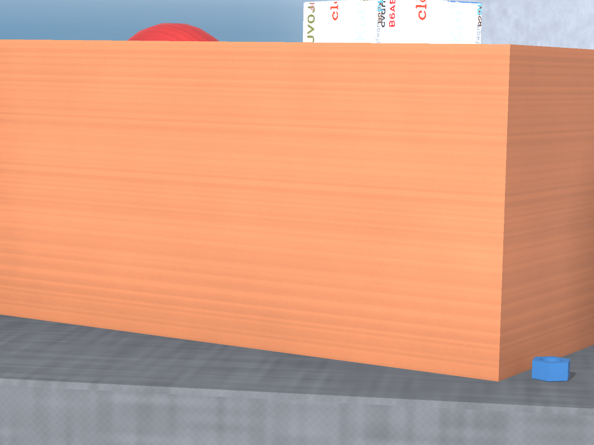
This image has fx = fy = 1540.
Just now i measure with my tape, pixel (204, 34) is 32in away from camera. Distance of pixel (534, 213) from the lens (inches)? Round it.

23in

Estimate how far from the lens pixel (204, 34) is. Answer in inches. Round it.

32in

